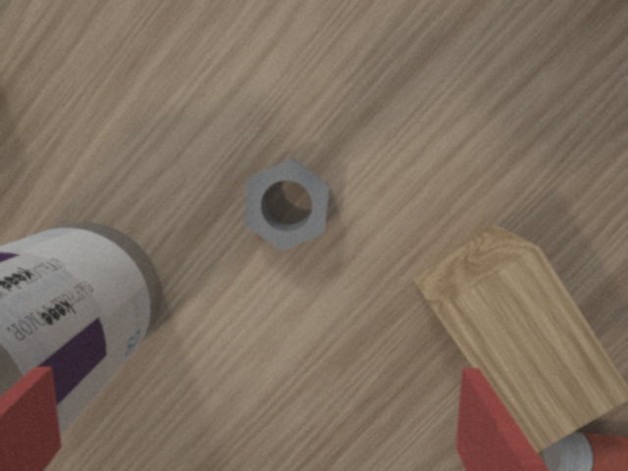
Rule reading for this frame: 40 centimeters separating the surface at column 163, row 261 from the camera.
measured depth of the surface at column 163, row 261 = 40 centimeters
